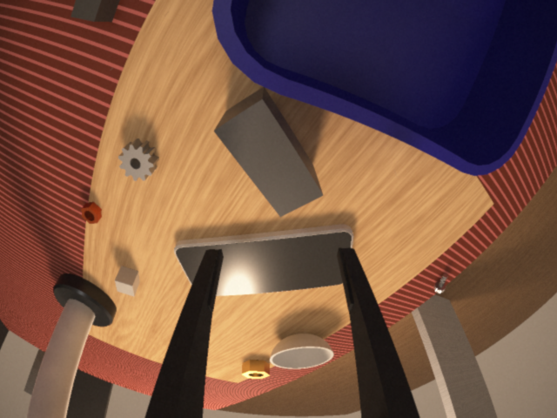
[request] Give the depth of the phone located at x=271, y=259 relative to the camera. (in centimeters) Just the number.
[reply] 20.3
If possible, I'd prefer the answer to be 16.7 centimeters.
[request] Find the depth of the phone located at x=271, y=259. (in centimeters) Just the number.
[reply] 20.3
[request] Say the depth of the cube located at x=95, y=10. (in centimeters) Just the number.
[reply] 8.1
